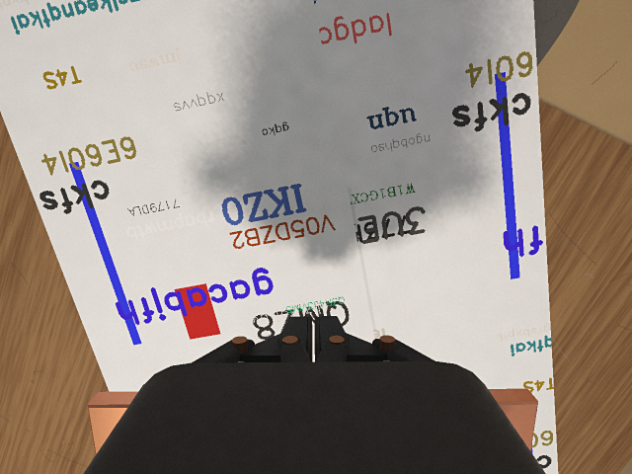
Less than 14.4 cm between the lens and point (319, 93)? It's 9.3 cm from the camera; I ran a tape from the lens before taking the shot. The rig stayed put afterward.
Yes.
